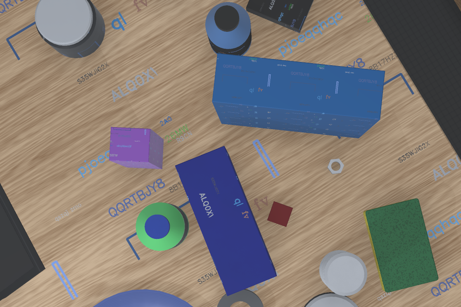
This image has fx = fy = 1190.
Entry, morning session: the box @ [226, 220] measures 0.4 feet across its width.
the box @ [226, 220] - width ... 0.4 feet.
